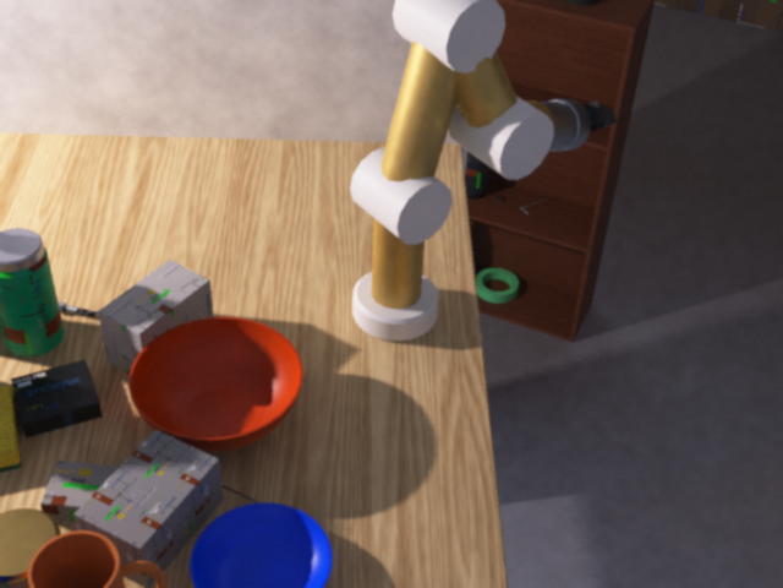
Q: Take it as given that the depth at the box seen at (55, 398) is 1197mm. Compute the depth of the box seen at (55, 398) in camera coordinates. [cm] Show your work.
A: Distance from the camera = 119.7 cm (from the question)
So the depth is 119.7 cm.
